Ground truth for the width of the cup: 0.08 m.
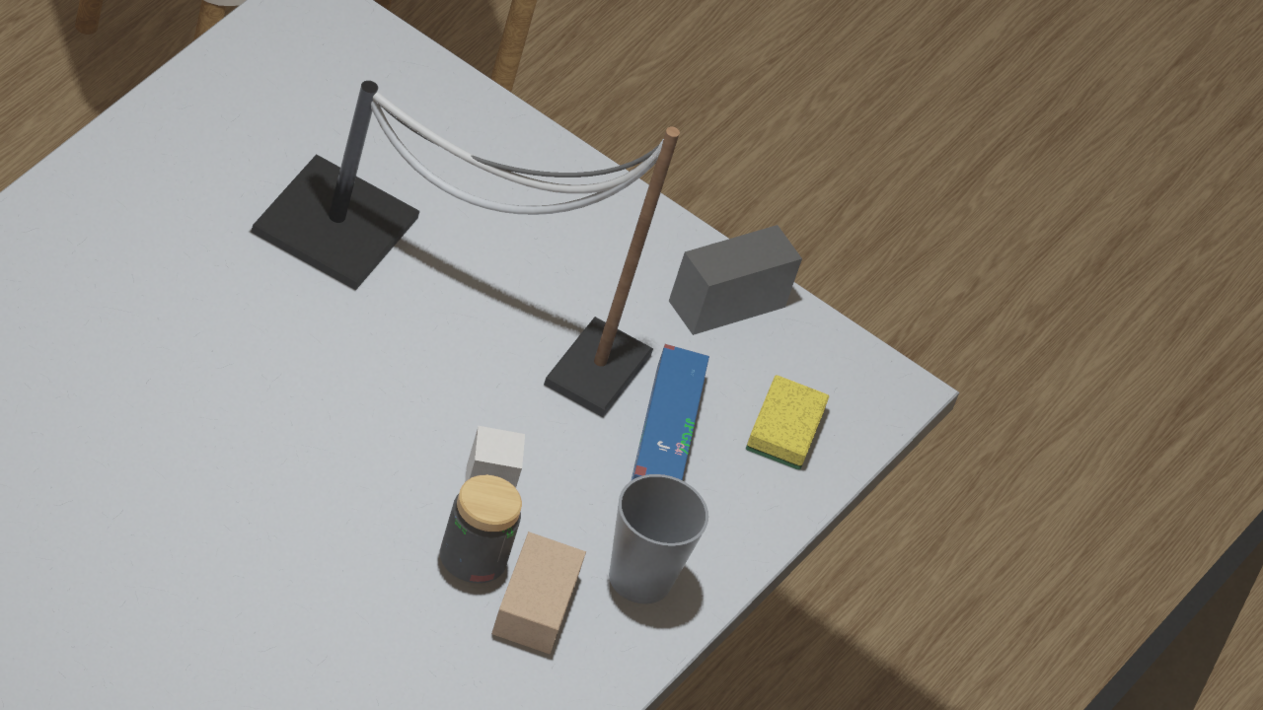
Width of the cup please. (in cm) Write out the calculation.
Physical size: about 8.0 cm (from the question)
Answer: 8.0 cm
